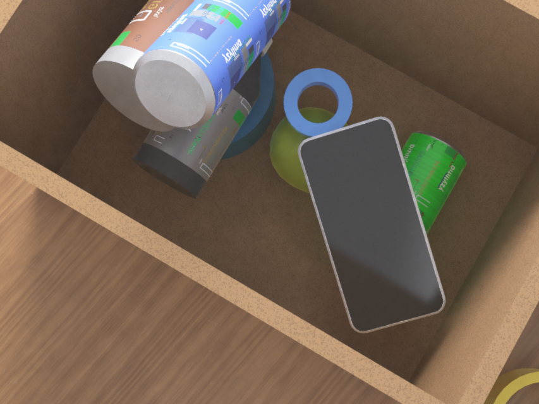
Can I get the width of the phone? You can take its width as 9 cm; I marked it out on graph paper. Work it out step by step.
Real size = 9.0 cm (from the question)
There's nothing to calculate: the width is 9.0 cm.
